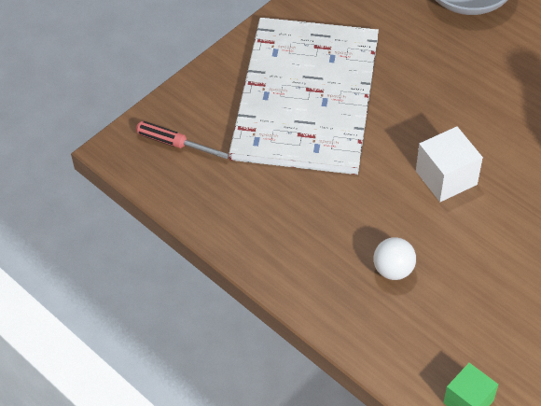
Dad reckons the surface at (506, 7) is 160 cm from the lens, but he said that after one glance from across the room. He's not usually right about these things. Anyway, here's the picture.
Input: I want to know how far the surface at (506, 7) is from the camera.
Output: about 134.2 cm
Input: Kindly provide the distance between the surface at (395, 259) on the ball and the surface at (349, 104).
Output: about 21.3 cm
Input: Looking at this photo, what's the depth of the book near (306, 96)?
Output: about 125.5 cm
